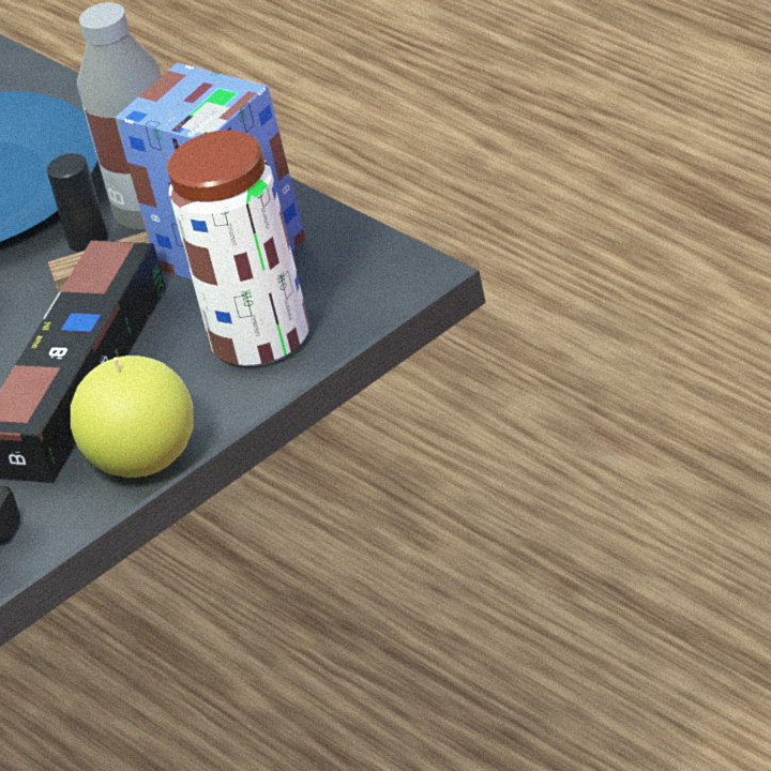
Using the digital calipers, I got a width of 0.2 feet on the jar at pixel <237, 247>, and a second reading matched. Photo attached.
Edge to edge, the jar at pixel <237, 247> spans 0.2 feet.
